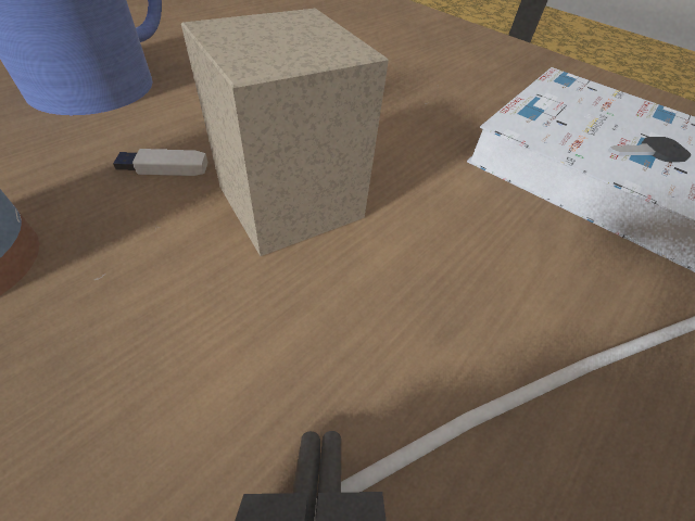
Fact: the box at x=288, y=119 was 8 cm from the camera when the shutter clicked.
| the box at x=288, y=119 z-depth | 8 cm |
